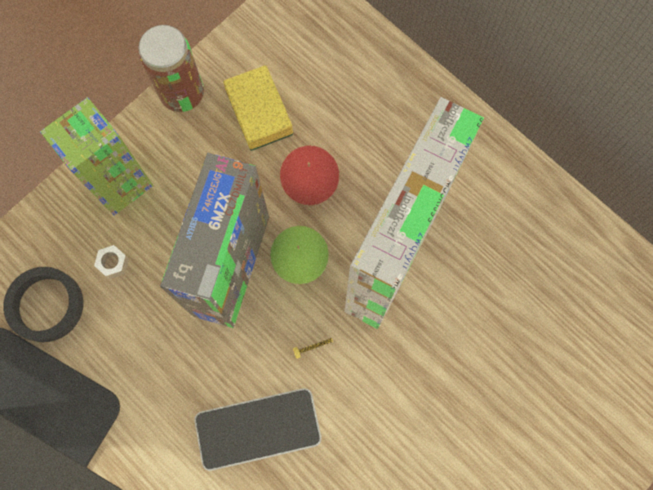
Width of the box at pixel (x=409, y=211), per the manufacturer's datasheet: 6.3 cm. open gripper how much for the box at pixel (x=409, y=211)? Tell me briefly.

6.3 cm wide.

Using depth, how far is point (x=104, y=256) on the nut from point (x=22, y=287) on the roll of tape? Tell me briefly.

It comes to 14.1 cm.

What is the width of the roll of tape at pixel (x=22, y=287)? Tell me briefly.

12.5 cm wide.

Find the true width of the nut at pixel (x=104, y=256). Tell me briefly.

5.8 cm wide.

